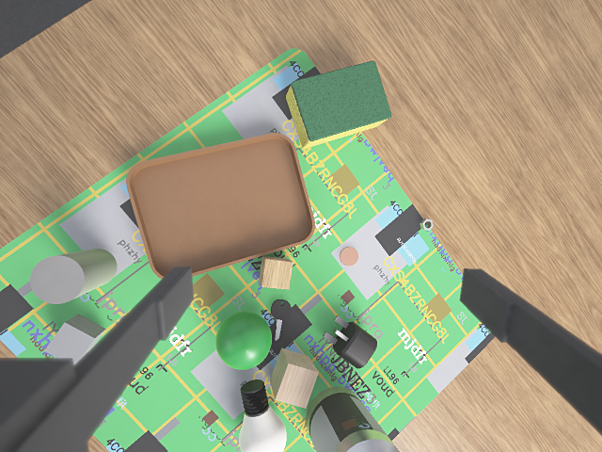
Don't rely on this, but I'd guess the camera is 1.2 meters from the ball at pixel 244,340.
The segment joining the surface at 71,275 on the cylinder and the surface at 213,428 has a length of 0.224 meters.
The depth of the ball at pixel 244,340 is 0.321 meters.
